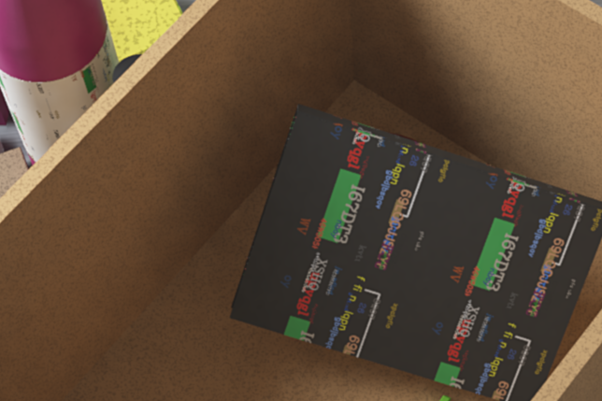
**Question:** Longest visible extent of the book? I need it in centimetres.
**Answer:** Approximately 20 cm.

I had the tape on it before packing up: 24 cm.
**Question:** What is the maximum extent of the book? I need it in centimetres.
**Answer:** 24 cm.

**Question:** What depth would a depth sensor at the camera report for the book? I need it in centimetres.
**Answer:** Approximately 119 cm.

